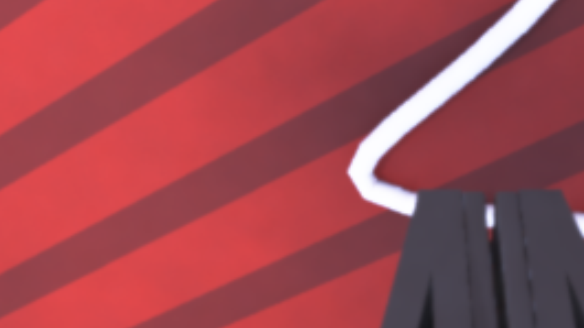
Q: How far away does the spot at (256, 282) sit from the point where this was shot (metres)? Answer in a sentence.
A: Seen from the camera, the spot at (256, 282) lies at a depth of 0.33 meters.
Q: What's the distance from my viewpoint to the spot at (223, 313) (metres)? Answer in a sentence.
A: The range from the camera to the spot at (223, 313) is 0.34 meters.
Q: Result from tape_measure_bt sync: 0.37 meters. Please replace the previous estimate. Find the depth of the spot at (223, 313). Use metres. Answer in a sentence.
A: The spot at (223, 313) has a depth from the camera of 0.37 meters.
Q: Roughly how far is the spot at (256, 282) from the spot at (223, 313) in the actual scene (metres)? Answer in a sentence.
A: As the crow flies, the spot at (256, 282) to the spot at (223, 313) is 0.02 meters.
